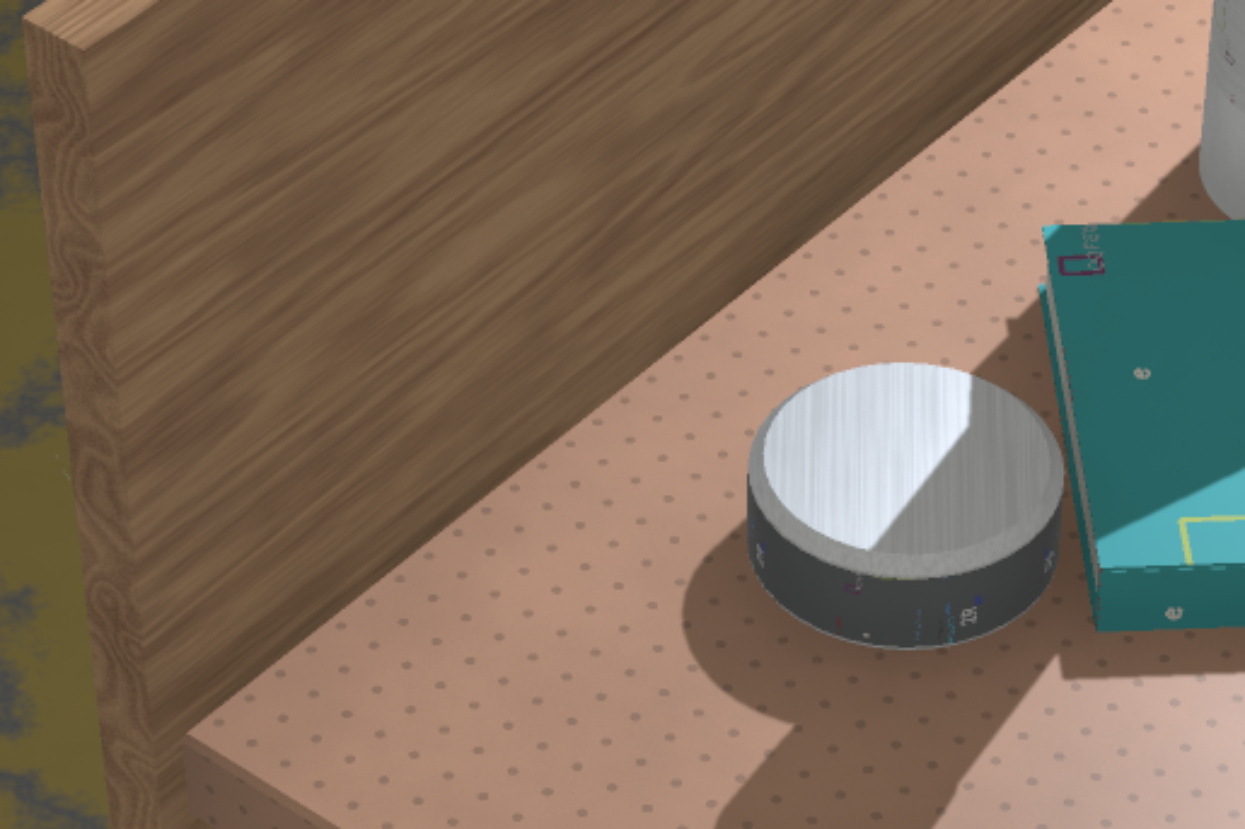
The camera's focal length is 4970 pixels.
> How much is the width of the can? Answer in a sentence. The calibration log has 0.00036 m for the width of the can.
I think there's been a mix-up: it looks like 0.08 m, not 0.00036 m.
